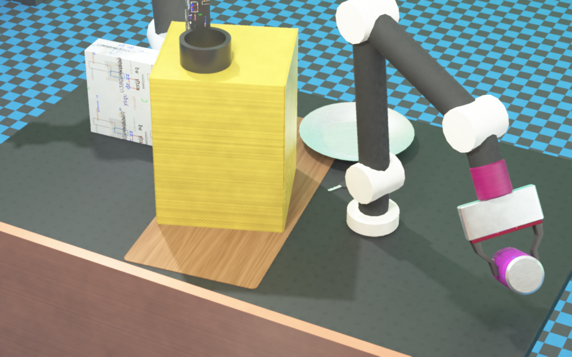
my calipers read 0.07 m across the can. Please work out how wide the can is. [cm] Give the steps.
True size = 7.0 cm (your figure)
So the width is 7.0 cm.
